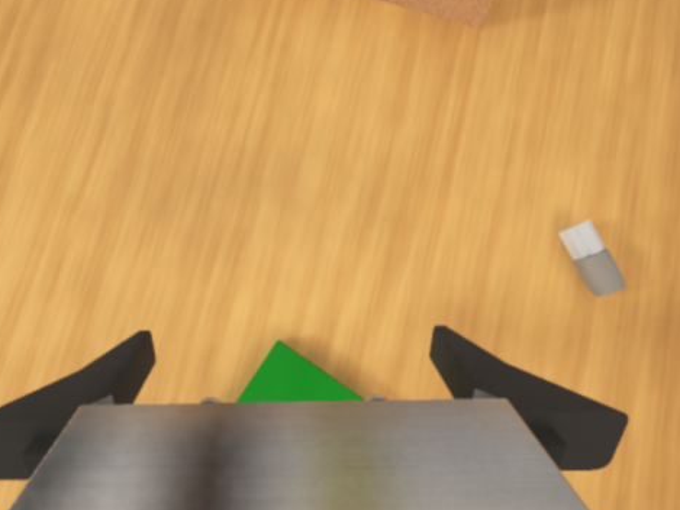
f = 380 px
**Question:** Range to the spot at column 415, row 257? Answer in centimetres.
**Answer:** Approx. 20 centimeters.

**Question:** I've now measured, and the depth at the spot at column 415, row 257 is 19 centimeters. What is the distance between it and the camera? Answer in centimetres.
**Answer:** 19 centimeters.

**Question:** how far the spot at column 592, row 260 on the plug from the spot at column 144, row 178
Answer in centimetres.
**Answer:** Approx. 21 centimeters.

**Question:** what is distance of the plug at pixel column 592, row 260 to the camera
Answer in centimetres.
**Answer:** Approx. 18 centimeters.

